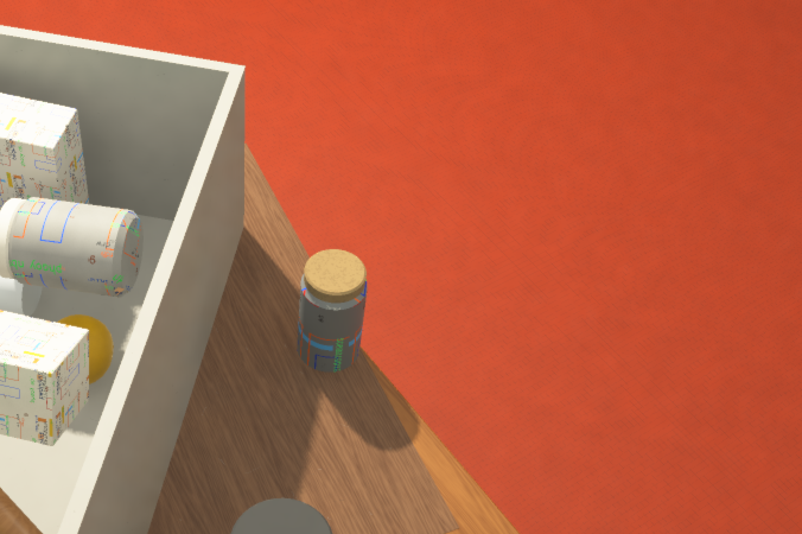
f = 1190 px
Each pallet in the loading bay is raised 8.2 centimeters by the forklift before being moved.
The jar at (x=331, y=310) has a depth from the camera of 110.3 centimeters.
